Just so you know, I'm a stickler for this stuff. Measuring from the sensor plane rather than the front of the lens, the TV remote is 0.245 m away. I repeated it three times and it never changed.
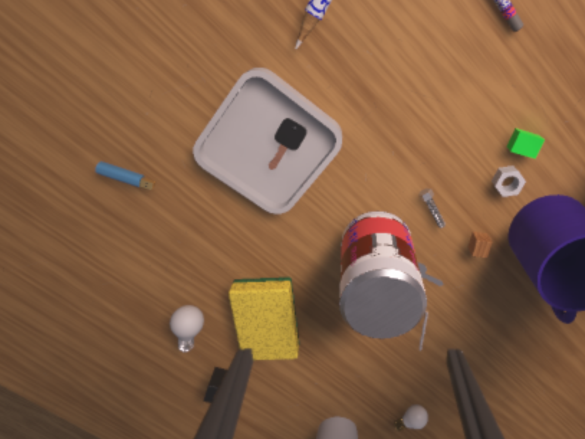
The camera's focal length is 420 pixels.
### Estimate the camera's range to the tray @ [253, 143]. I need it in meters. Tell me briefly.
In camera coordinates, the tray @ [253, 143] has a depth of 0.412 m.

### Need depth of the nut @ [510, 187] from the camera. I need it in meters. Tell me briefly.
Along the camera's viewing axis, the nut @ [510, 187] is 0.395 m out.

